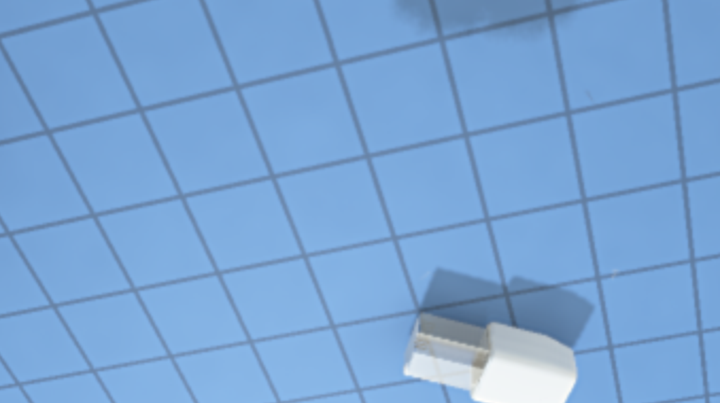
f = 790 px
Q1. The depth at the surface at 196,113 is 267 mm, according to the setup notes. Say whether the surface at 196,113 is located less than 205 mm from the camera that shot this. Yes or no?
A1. no

